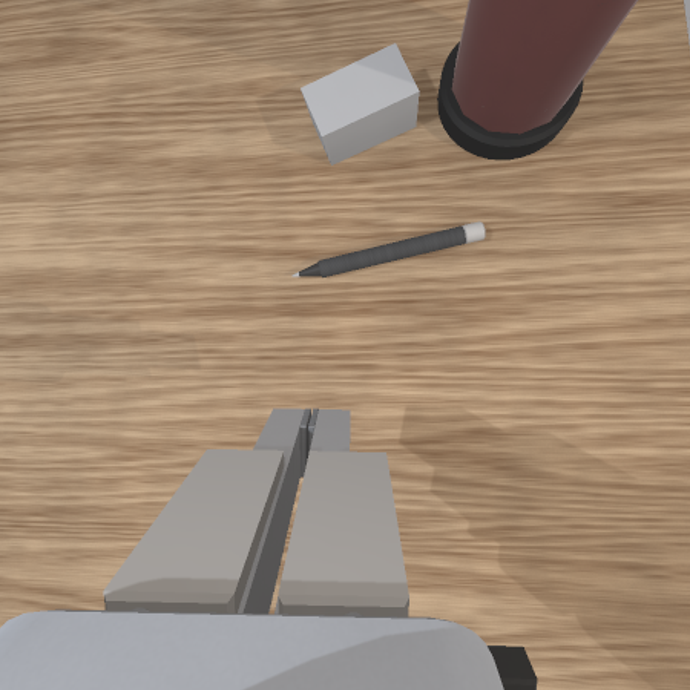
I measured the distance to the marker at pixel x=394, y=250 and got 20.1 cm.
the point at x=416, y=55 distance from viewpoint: 21.1 cm.
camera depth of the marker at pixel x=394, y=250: 20.1 cm.
